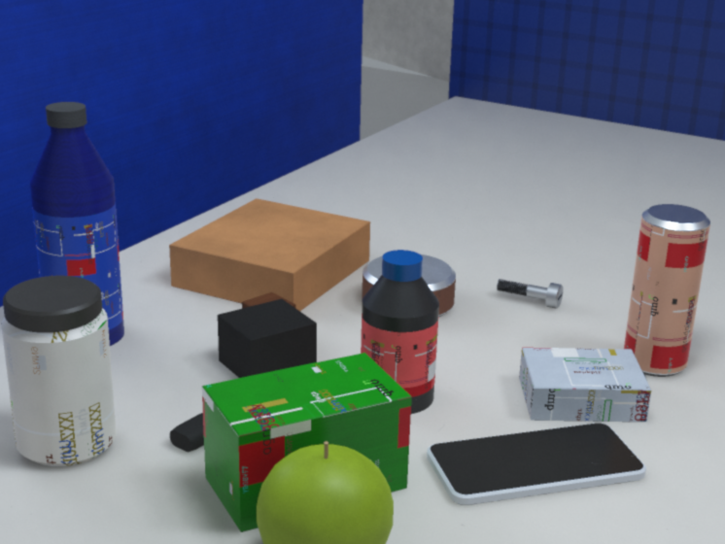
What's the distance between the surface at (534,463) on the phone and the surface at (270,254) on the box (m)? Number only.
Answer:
0.355
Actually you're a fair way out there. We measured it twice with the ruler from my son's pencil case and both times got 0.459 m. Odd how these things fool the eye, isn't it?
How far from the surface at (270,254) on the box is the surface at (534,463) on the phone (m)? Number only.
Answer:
0.459
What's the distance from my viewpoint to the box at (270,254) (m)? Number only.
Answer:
1.322
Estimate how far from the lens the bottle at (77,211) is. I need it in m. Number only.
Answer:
1.141
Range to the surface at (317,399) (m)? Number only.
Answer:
0.929
